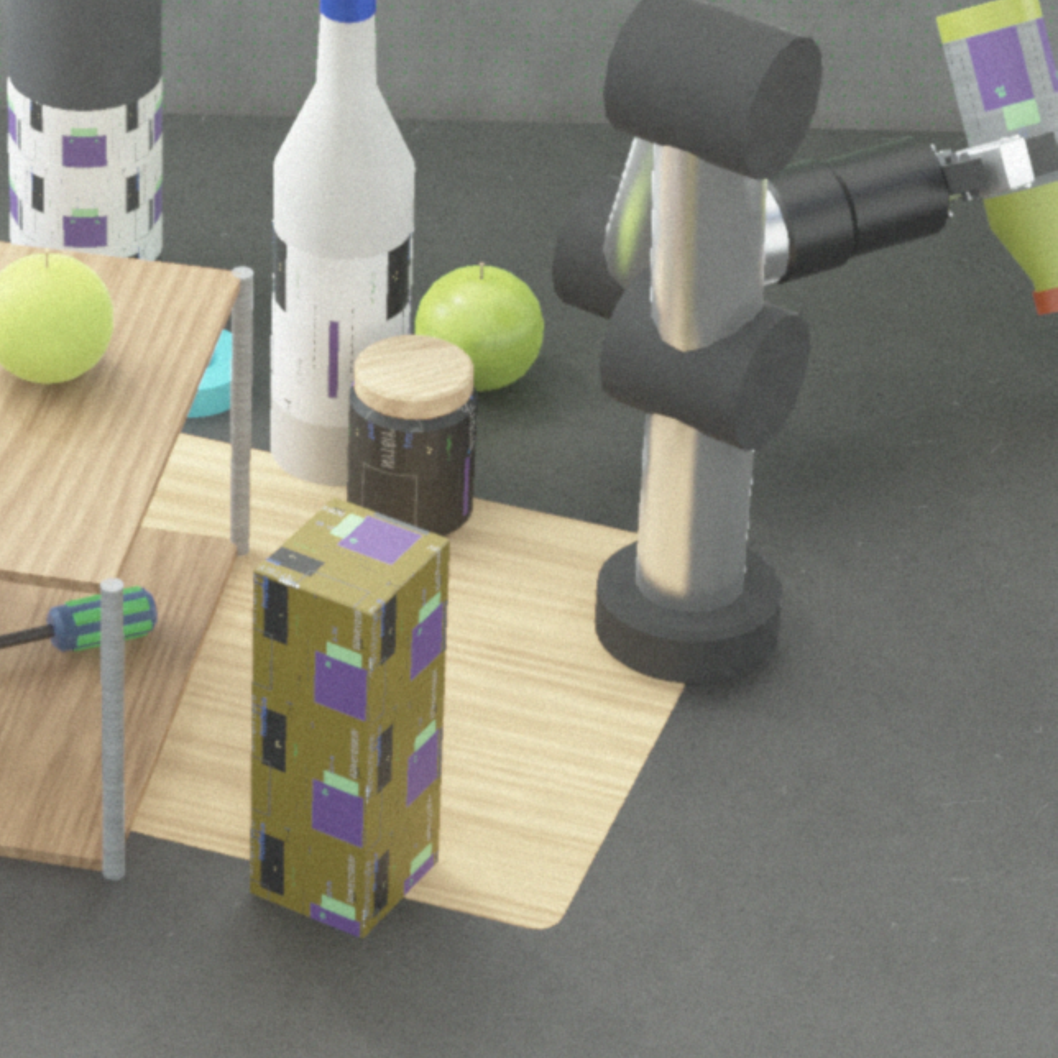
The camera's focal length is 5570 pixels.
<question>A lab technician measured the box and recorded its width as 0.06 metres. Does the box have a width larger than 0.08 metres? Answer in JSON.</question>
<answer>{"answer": false}</answer>
